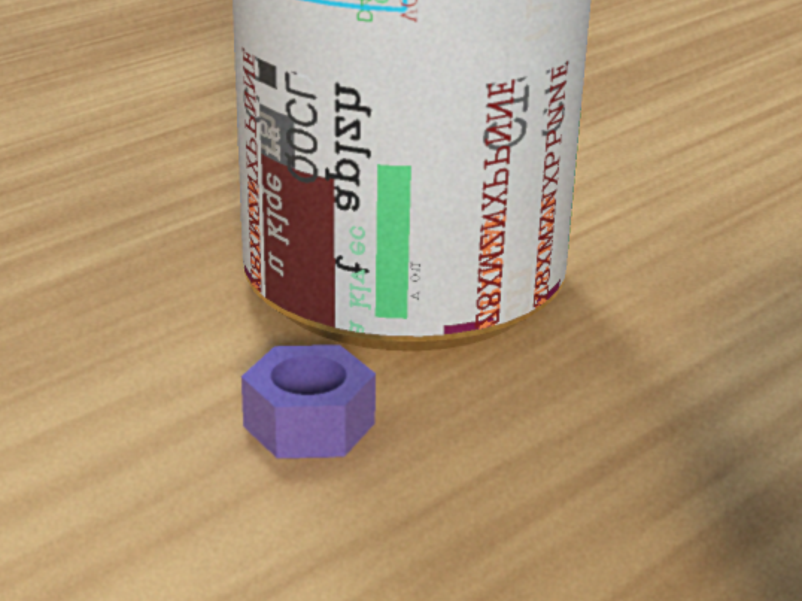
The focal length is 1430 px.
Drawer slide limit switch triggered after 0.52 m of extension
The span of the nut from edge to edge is 0.018 m.
